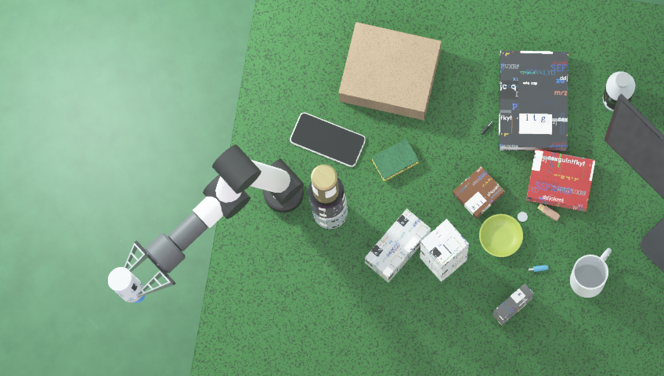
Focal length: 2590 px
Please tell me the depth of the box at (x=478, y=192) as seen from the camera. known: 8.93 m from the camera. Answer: 8.93 m
